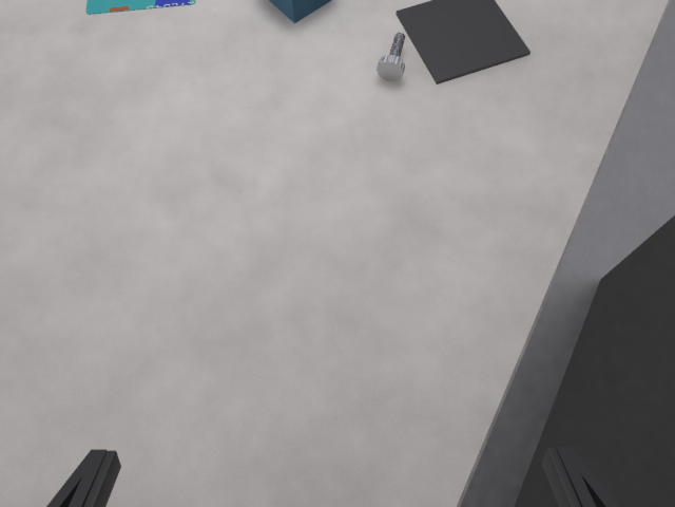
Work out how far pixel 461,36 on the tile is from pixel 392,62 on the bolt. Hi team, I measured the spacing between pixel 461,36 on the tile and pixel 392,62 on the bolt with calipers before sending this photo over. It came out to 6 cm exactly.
6 cm.

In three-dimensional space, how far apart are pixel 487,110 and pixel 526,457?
76 cm.

